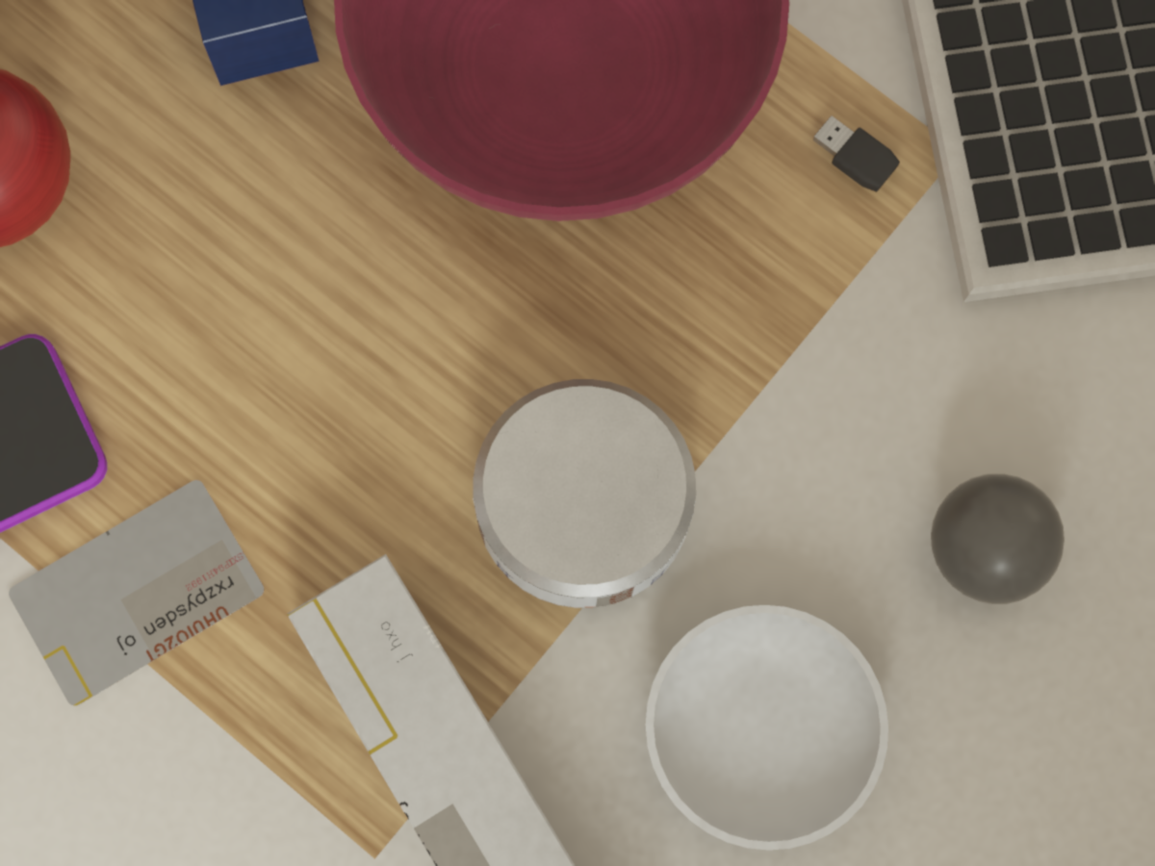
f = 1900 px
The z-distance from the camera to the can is 28.3 inches.
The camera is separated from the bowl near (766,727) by 28.8 inches.
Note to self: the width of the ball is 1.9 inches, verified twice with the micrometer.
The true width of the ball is 1.9 inches.
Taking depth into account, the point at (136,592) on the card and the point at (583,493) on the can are 7 inches apart.
